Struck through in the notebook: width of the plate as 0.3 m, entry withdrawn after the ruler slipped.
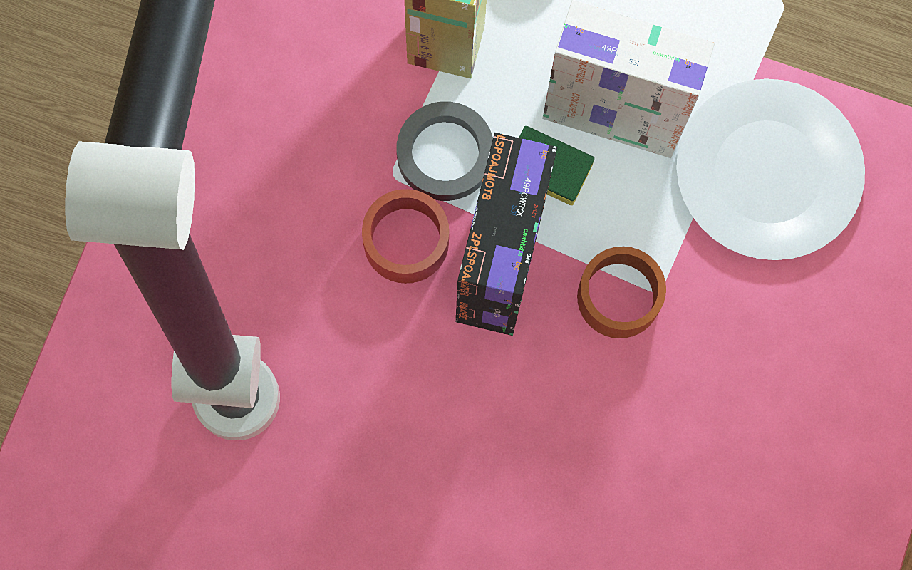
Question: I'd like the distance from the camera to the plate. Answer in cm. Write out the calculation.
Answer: Actual size ≈ 21.0 cm
Edge pixels: (704, 102), (836, 235)
Apparent size = sqrt((836 - 704)^2 + (235 - 102)^2) = 187 px
Focal length ≈ 1740 px
Distance from the camera = focal length * actual size / apparent size = 1740 * 21.0 / 187 = 195.4 cm
